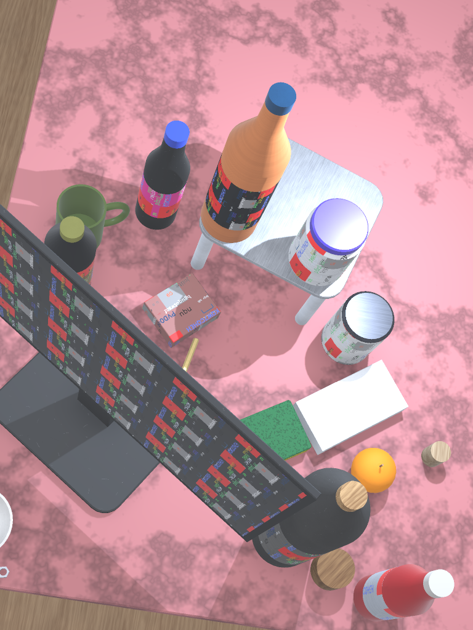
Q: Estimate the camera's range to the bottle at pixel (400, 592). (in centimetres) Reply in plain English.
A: Measured from the camera, the bottle at pixel (400, 592) is 117 centimetres away.
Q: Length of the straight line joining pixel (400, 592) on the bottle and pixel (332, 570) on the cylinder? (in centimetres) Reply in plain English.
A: The distance from pixel (400, 592) on the bottle to pixel (332, 570) on the cylinder is 13.9 centimetres.
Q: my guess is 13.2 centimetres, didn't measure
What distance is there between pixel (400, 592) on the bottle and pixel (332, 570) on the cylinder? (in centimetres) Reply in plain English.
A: Between pixel (400, 592) on the bottle and pixel (332, 570) on the cylinder, the distance is 13.9 centimetres.
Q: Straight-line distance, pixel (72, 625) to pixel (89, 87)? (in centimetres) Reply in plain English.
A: The distance from pixel (72, 625) to pixel (89, 87) is 100.6 centimetres.
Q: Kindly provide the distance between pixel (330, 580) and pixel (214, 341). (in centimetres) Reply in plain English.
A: Pixel (330, 580) and pixel (214, 341) are 36 centimetres apart.
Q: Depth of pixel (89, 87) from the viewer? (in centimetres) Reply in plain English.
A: The z-distance from the camera to pixel (89, 87) is 149.7 centimetres.
